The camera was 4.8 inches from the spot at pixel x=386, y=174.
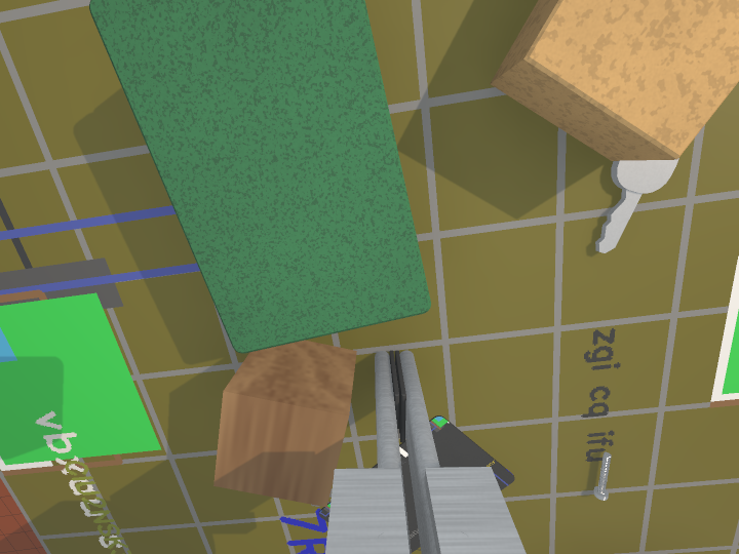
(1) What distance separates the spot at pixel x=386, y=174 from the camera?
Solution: 4.8 inches
